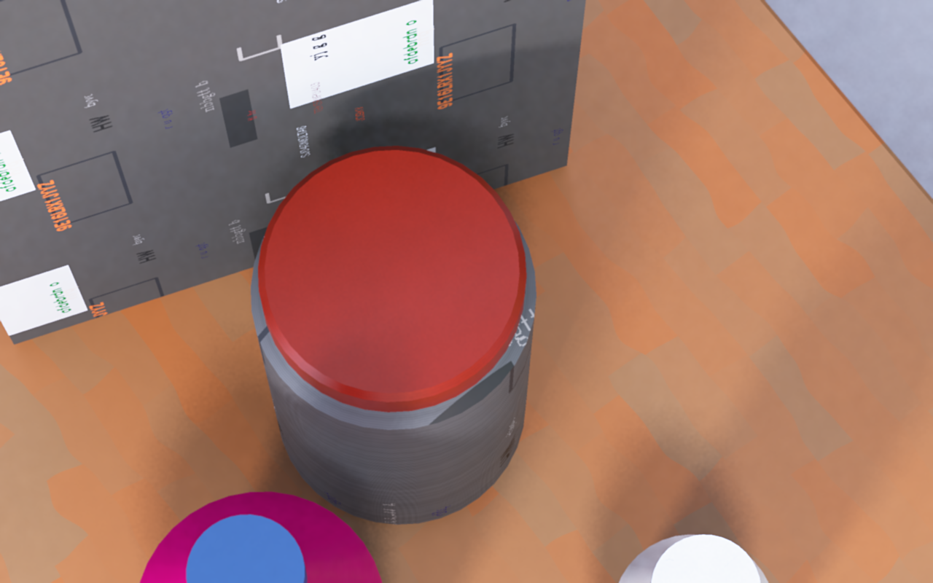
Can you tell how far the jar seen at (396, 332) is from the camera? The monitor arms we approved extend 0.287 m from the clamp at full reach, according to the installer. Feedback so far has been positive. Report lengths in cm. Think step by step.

Actual size ≈ 7.8 cm
Endpoints: (265, 366), (535, 302)
Size in pixels = √((535 - 265)² + (366 - 302)²) = 277 px
Focal length ≈ 2830 px
Distance = focal length × actual size / size in pixels = 2830 × 7.8 / 277 = 79.7 cm
